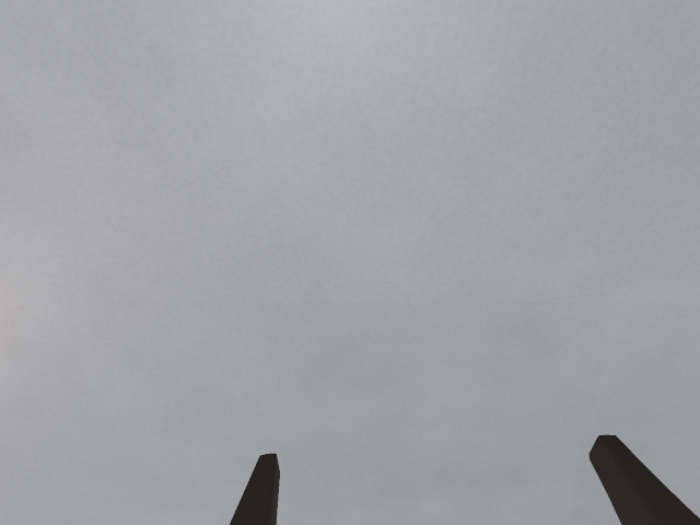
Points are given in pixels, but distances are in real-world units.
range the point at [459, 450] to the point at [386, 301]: 55 mm
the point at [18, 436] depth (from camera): 109 mm
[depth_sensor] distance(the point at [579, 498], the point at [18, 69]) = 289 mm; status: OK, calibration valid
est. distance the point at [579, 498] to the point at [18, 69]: 289 mm
